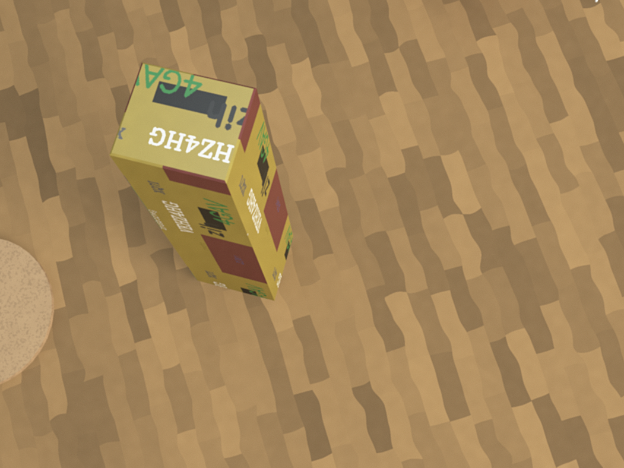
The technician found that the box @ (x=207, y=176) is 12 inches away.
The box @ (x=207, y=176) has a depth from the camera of 12 inches.
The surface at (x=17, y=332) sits 18.5 inches from the camera.
